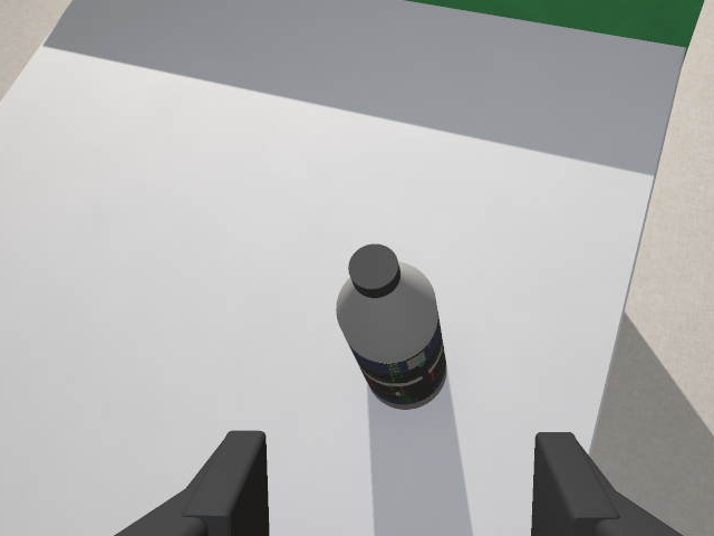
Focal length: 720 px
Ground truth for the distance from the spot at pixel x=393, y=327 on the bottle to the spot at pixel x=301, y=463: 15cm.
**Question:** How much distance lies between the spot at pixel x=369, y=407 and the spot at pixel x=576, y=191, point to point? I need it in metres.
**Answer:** 0.219

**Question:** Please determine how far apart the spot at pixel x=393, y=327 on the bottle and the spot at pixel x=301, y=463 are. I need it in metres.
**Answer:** 0.15

